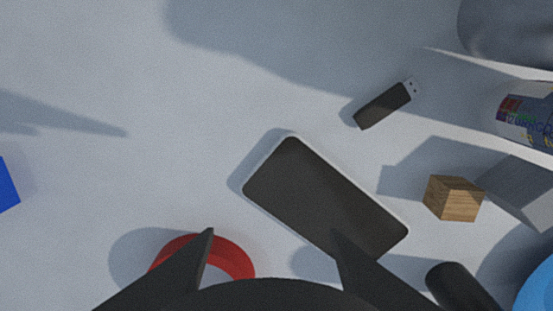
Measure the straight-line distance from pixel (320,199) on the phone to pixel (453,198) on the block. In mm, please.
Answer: 97mm
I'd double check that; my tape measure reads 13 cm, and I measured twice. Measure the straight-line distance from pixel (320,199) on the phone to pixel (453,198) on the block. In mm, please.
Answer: 130mm
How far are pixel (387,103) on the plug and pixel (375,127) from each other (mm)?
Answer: 29mm
